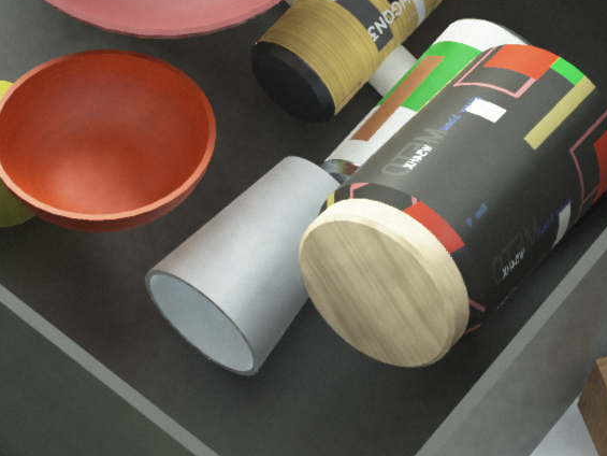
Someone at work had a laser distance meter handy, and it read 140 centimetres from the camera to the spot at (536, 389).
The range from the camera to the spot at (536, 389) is 140 centimetres.
